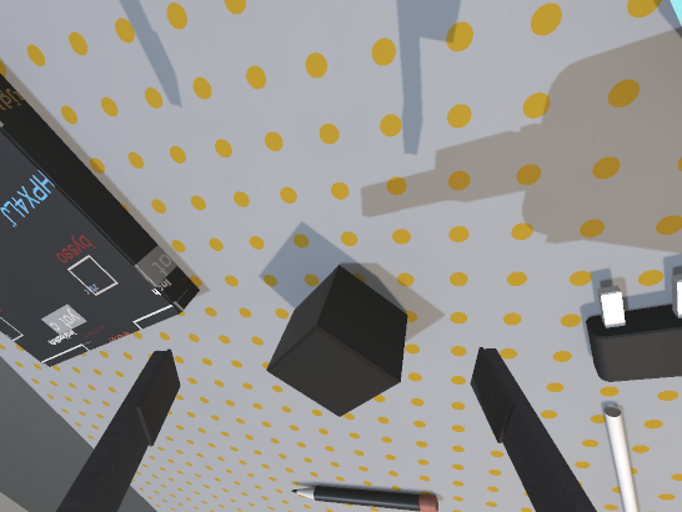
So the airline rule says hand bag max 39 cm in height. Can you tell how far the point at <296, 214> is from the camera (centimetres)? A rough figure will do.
16
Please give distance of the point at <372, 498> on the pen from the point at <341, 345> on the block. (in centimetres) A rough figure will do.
21
